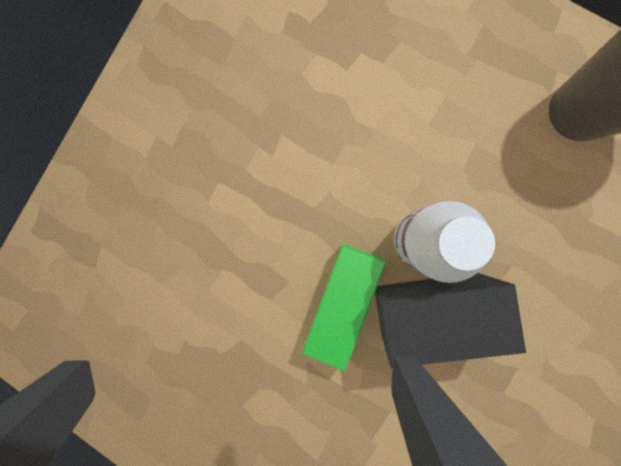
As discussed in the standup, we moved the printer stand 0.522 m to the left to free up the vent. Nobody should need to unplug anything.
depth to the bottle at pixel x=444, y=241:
0.204 m.
